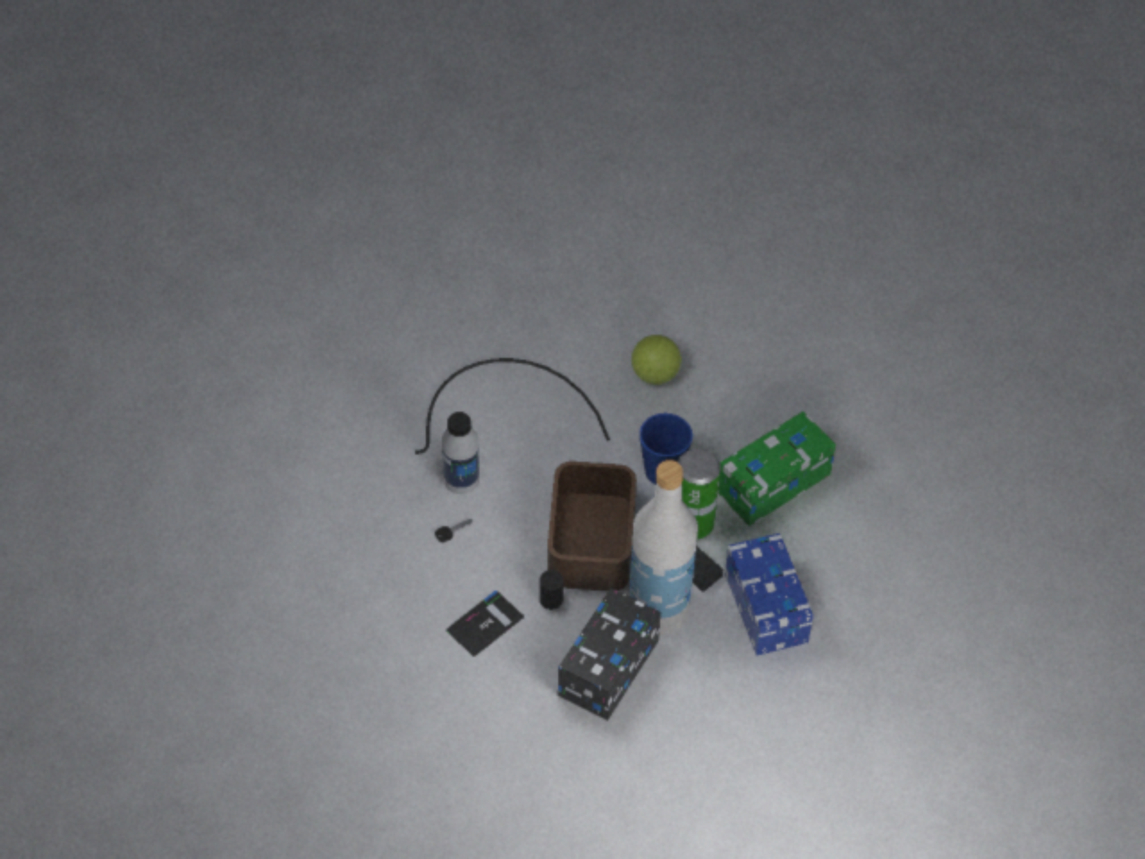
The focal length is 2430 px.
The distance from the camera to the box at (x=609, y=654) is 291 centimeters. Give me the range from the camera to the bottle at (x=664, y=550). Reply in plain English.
285 centimeters.
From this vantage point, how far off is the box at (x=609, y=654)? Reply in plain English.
The answer is 291 centimeters.
